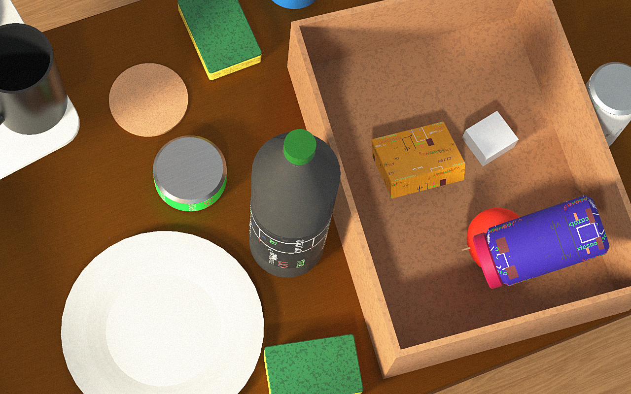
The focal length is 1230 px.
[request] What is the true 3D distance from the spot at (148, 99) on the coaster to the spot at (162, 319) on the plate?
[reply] Roughly 27 centimeters
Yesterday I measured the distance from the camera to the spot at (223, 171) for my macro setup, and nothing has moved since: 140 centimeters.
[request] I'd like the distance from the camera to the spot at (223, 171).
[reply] 140 centimeters
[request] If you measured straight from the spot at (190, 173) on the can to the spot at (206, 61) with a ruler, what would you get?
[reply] Roughly 15 centimeters
